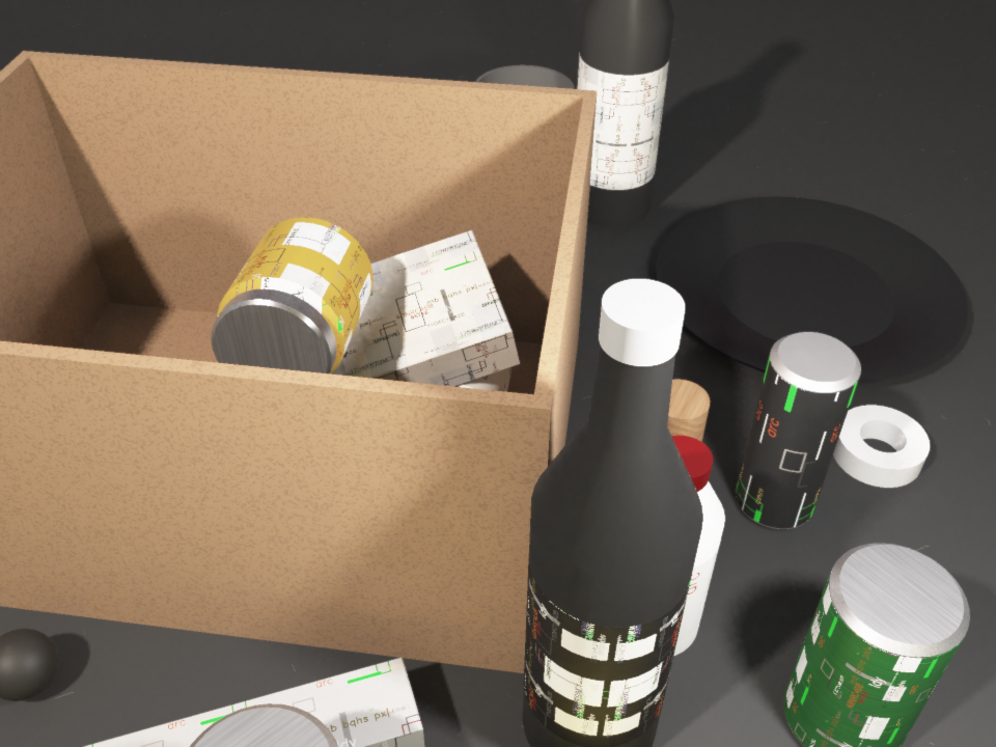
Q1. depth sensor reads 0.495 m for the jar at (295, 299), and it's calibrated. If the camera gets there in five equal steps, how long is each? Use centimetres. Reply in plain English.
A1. That comes to 9.9 cm.

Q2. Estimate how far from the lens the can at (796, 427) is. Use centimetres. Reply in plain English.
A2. Relative to the camera, the can at (796, 427) sits at a depth of 53.5 cm.

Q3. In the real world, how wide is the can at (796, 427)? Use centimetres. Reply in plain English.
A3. For the can at (796, 427), the width is 4.6 cm.

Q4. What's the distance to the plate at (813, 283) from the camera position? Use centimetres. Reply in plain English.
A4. Seen from the camera, the plate at (813, 283) lies at a depth of 76.5 cm.

